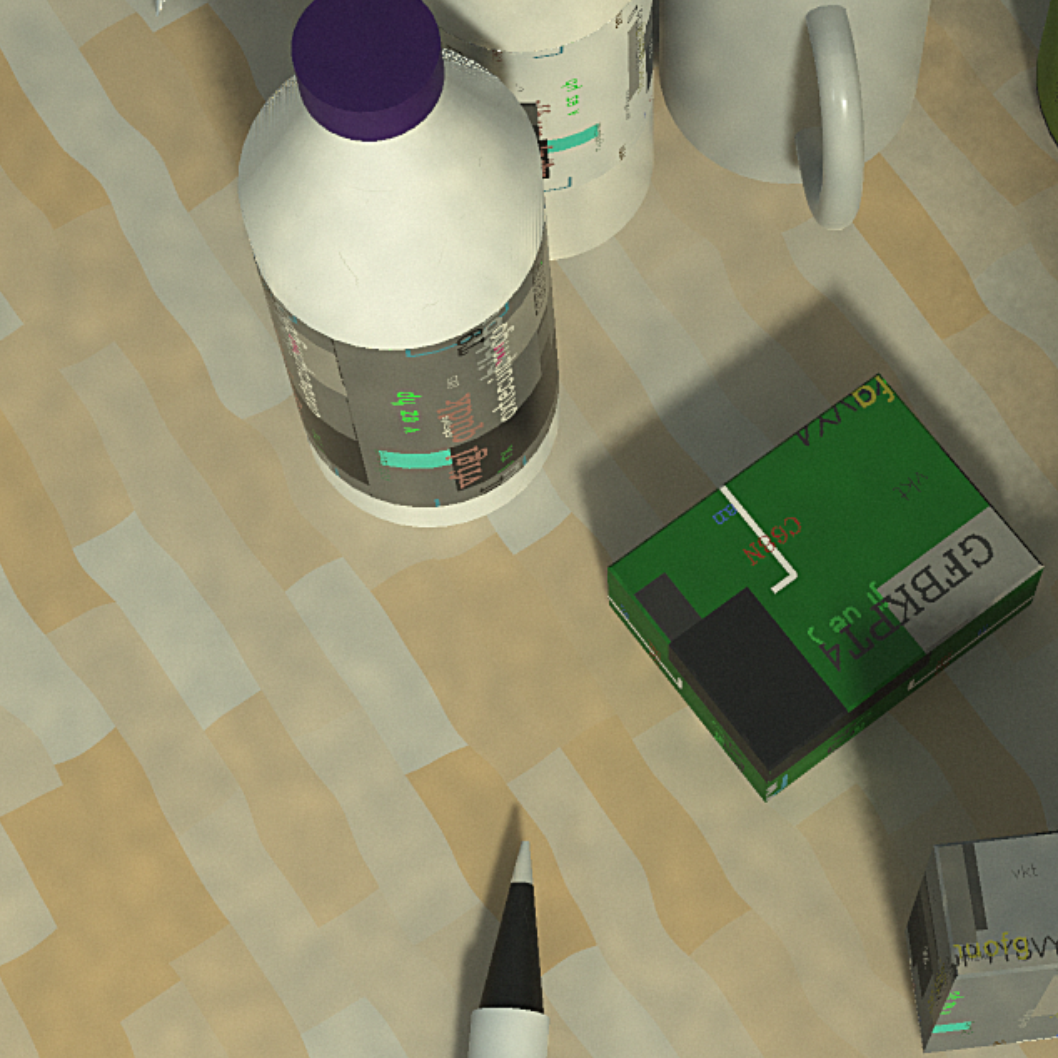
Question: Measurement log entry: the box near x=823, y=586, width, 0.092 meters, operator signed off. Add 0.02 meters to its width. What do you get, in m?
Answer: 0.112 meters

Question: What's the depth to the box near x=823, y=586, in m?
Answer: 0.788 meters

